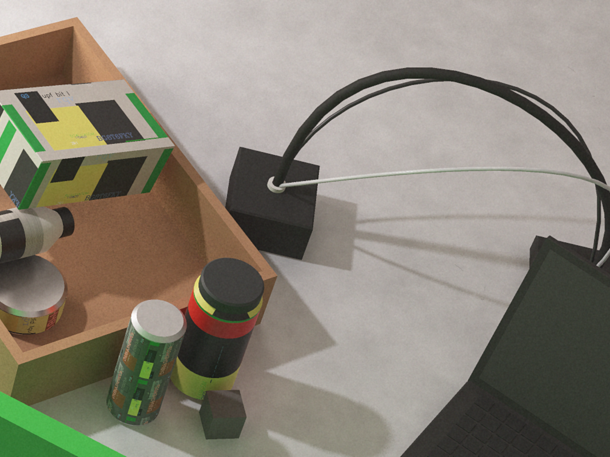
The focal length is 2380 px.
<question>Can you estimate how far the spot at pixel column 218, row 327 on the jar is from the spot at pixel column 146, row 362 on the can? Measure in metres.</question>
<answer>Around 0.08 m.</answer>
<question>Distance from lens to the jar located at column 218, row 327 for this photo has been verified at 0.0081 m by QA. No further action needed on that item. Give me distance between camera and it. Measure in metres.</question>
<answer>0.0081 m can't be right. It looks like about 2.27 m.</answer>
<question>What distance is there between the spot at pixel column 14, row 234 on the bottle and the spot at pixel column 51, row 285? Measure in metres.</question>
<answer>Around 0.07 m.</answer>
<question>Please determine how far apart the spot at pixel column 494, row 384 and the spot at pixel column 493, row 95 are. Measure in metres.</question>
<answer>Around 0.47 m.</answer>
